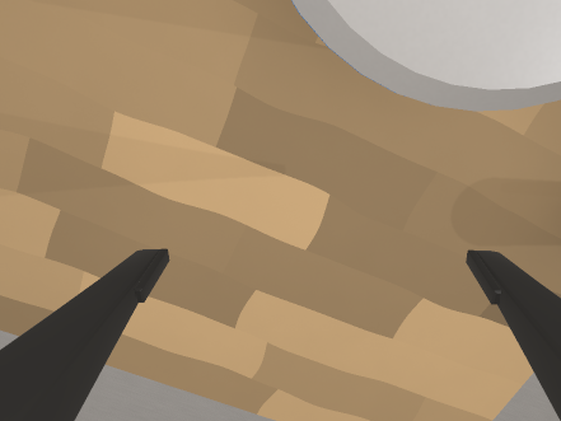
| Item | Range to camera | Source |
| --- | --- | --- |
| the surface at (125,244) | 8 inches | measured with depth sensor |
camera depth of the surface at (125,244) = 8 inches.
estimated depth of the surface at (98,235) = 8 inches.
